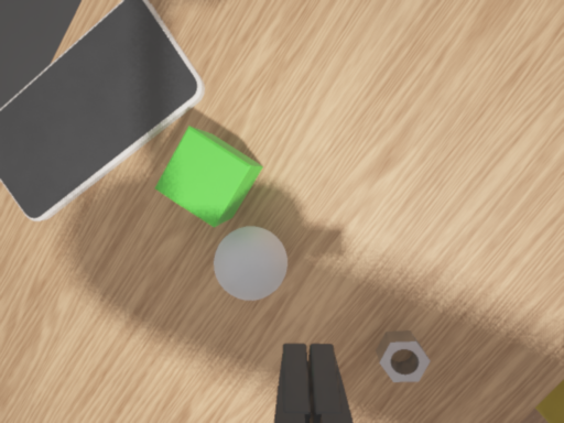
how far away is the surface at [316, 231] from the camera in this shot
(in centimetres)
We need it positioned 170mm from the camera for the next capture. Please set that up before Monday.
20.2cm
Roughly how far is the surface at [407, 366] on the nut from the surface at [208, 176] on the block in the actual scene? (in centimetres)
16.8cm
